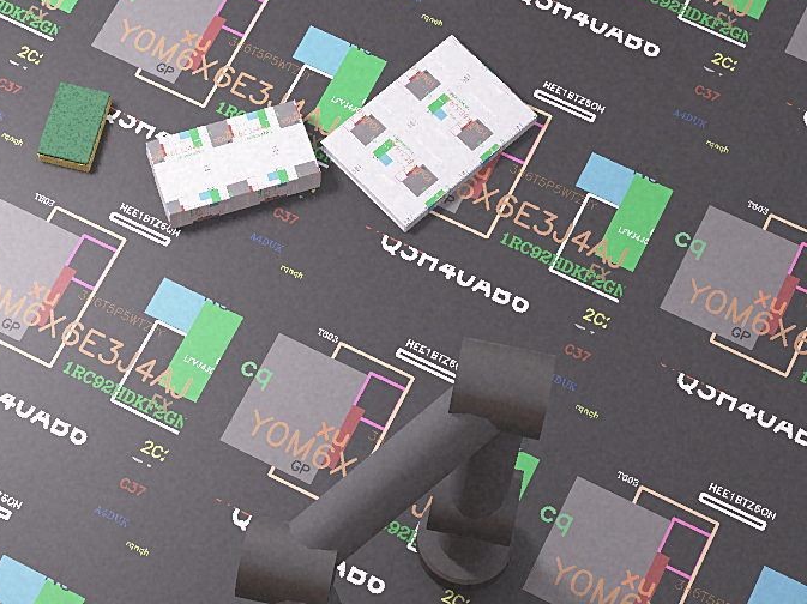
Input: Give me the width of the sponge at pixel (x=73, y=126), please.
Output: About 0.06 m.
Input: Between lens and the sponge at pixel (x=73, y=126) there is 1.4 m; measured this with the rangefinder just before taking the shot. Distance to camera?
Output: 1.4 m.
